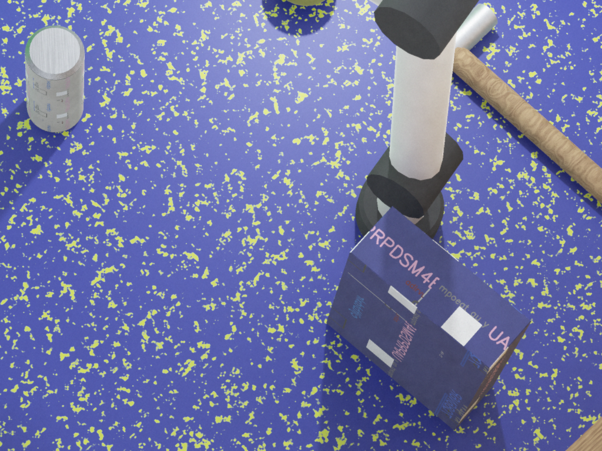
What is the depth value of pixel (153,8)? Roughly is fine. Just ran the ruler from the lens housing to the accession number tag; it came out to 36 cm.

The scene depth at pixel (153,8) is 237 cm.

